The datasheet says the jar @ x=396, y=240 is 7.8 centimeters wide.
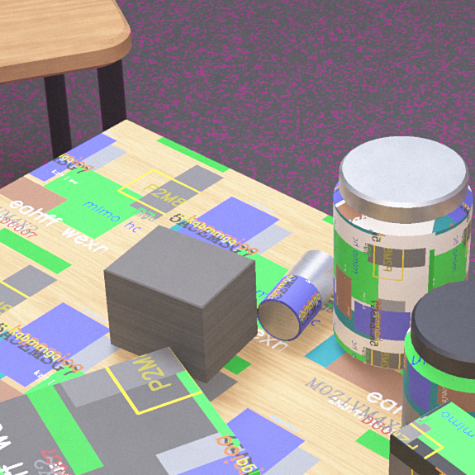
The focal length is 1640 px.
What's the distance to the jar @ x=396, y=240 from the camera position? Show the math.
True size: about 7.8 cm (your figure)
Opposite edges: (334, 252), (468, 254)
Size in the image = sqrt((468 - 334)^2 + (254 - 252)^2) = 134 px
Depth = focal length * true size / size in the image = 1640 * 7.8 / 134 = 95.5 cm
